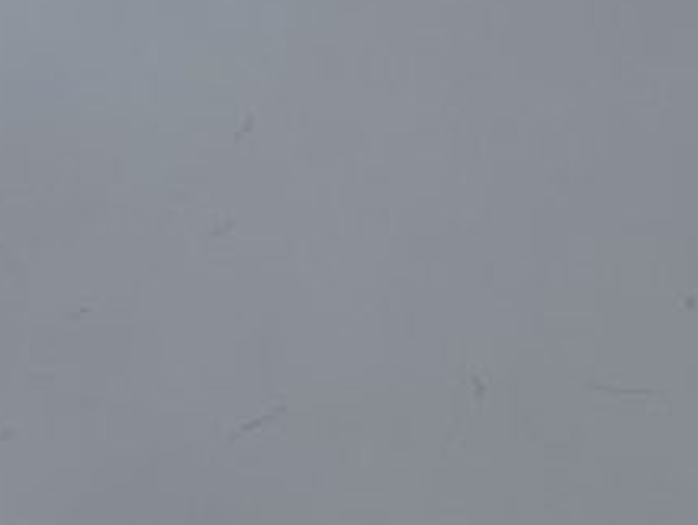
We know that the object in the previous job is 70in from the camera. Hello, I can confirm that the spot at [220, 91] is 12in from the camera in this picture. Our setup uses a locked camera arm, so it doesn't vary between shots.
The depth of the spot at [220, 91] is 12in.
